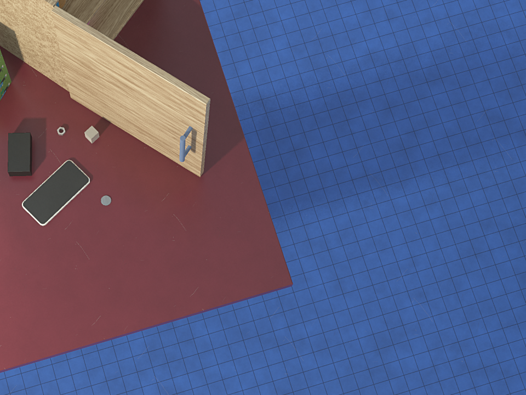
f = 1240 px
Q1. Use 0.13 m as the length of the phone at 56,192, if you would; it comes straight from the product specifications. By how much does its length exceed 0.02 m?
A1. 0.11 m.

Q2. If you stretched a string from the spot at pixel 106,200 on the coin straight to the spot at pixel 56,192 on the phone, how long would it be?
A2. 0.1 m.

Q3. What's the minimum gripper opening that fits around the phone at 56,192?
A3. 0.06 m.

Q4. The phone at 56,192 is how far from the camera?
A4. 2.41 m.

